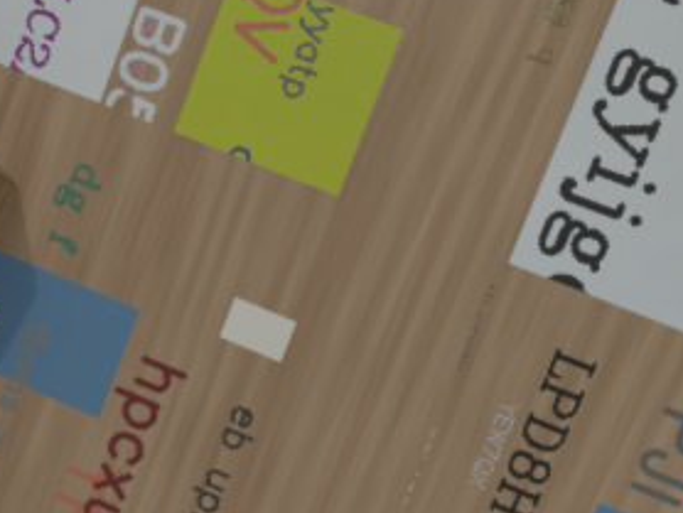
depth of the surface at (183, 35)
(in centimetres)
31 centimeters
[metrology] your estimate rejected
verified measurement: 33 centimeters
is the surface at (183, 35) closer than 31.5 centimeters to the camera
no
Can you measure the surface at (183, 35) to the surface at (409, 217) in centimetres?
6.9 centimeters
